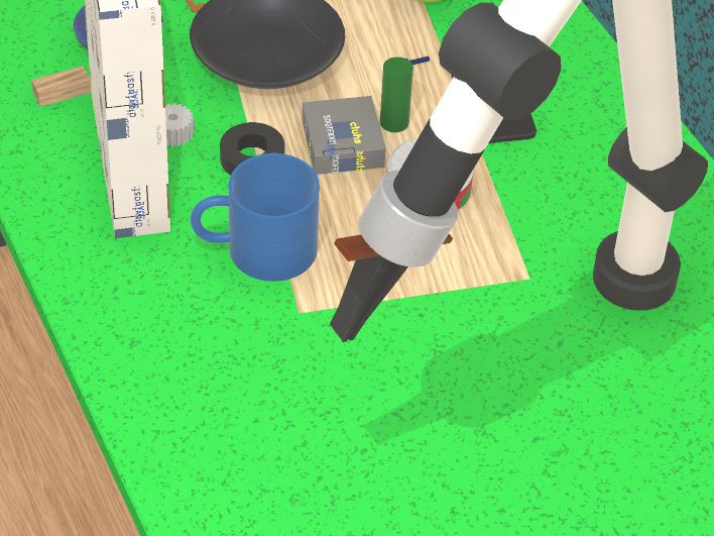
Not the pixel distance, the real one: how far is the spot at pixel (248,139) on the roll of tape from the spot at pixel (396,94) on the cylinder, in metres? 0.16 m
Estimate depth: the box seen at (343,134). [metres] It's about 1.99 m away.
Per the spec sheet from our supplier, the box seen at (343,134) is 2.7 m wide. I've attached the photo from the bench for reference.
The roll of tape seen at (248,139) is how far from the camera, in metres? Maybe 2.01 m.
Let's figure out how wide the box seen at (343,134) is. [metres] Roughly 0.08 m. The 2.7 m figure must have the wrong number or unit.
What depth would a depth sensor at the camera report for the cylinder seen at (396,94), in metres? 2 m from the camera.
